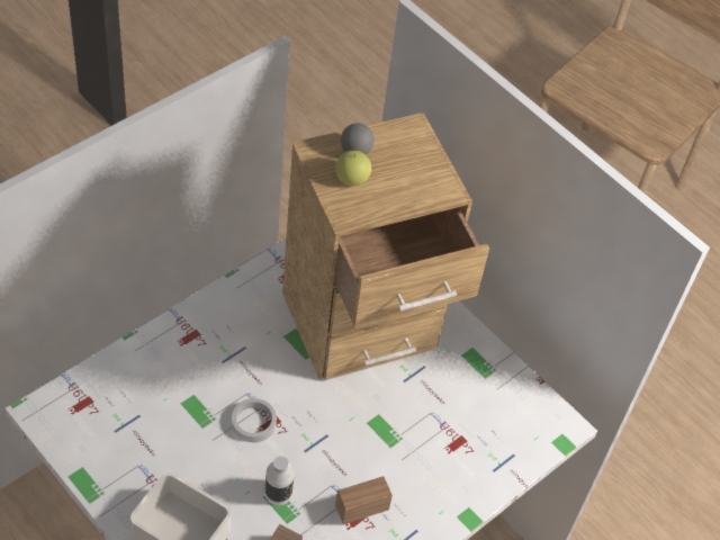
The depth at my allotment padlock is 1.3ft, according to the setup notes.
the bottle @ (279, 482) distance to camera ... 8.6ft
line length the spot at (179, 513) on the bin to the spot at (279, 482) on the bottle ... 0.7ft
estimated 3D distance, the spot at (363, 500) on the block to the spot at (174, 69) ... 7.6ft
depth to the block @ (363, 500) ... 8.7ft
